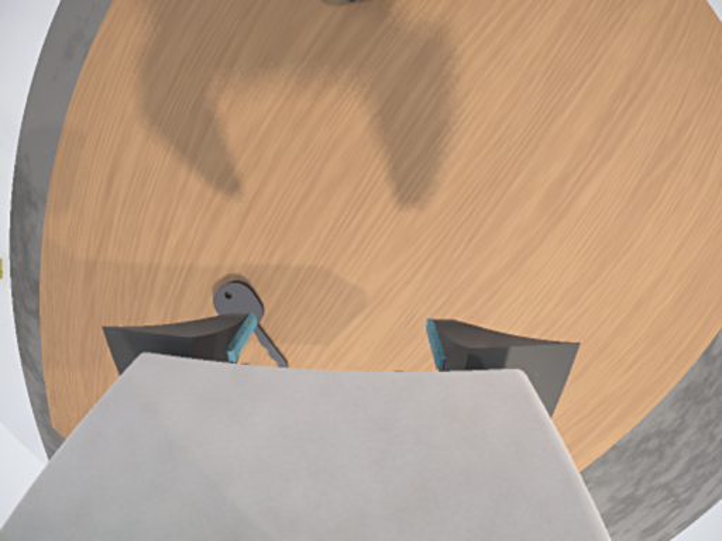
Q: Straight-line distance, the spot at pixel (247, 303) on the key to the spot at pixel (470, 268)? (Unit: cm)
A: 10
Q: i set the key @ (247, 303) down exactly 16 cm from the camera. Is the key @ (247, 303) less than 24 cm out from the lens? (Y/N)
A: Y
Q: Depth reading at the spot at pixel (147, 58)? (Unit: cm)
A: 12
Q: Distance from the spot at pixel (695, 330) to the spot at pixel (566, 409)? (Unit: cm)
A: 11
